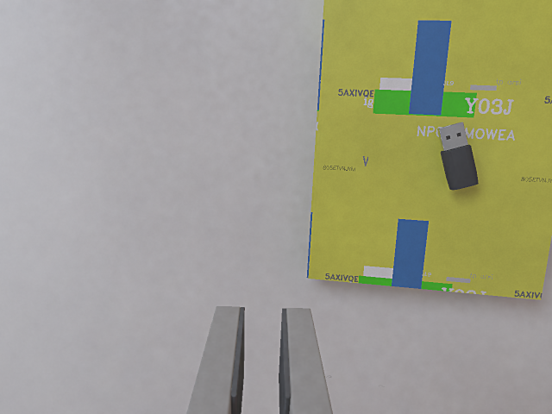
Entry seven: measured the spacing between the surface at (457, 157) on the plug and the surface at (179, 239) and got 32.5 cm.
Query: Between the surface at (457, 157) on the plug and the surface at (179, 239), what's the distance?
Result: 32.5 cm
